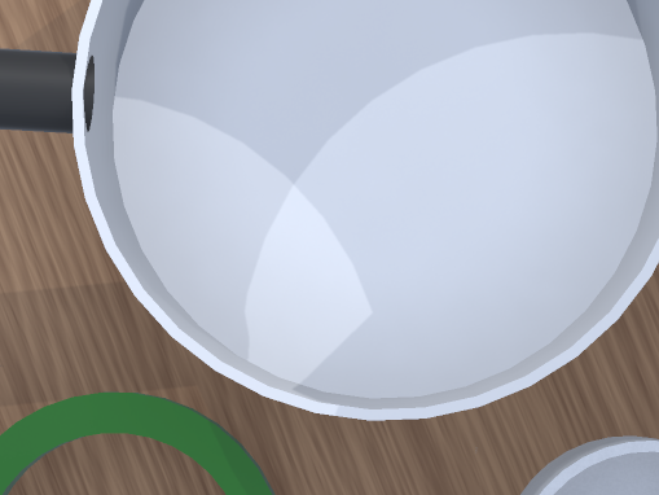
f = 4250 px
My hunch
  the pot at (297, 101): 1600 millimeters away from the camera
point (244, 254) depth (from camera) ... 1237 millimeters
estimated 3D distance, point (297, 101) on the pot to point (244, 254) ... 47 millimeters
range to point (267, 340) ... 1237 millimeters
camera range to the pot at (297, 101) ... 1239 millimeters
